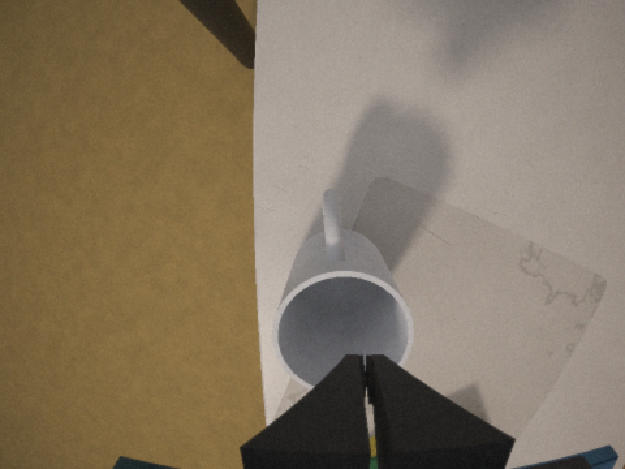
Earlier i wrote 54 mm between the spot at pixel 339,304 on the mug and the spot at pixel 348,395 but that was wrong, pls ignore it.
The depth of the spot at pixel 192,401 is 1390 mm.
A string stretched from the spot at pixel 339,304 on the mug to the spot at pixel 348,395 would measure 209 mm.
